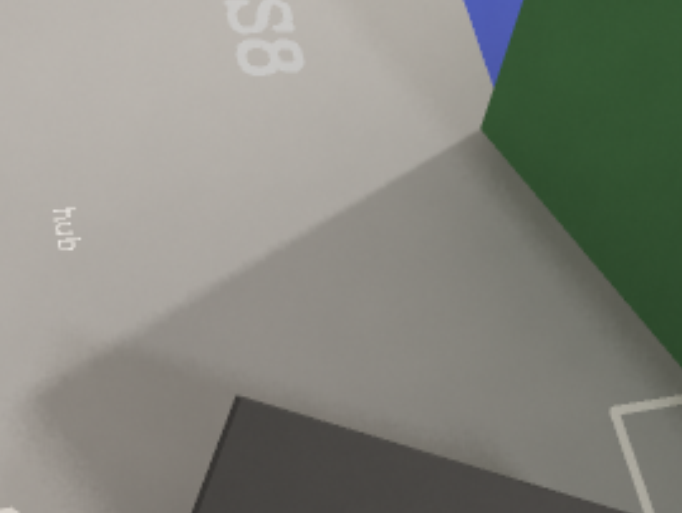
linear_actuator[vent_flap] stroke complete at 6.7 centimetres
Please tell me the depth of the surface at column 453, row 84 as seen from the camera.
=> The range from the camera to the surface at column 453, row 84 is 21.3 centimetres.
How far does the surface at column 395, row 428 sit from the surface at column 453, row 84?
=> The distance from the surface at column 453, row 84 to the surface at column 395, row 428 is 6.9 centimetres.
